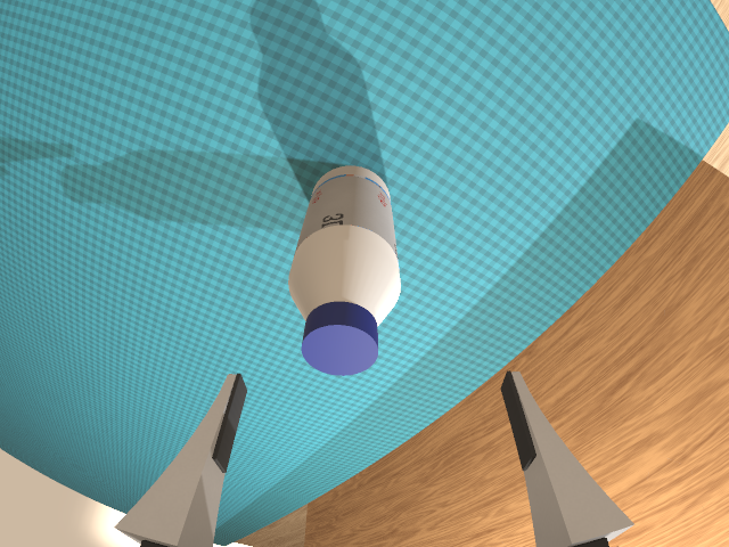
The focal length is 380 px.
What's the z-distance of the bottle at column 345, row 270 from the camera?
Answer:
approx. 6in
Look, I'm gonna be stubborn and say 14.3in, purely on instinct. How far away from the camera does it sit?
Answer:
approx. 6in
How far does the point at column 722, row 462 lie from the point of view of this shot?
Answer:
approx. 10.6in
